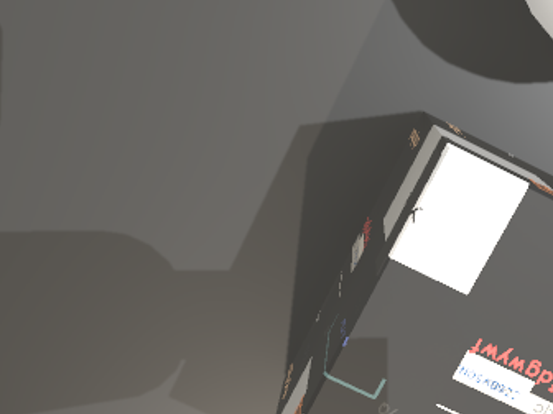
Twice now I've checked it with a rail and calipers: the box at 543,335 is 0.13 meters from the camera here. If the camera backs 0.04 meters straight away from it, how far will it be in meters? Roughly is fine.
0.17 meters
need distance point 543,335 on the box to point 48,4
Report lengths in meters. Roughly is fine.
0.14 meters
